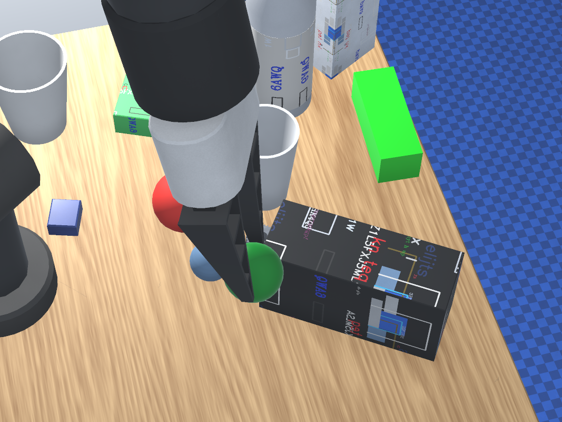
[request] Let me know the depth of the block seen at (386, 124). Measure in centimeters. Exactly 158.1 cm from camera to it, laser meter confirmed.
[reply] 158.1
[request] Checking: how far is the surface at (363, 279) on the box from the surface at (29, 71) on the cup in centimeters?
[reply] 54.3
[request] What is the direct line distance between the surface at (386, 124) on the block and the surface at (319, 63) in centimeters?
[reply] 16
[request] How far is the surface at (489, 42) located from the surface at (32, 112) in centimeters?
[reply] 200.4
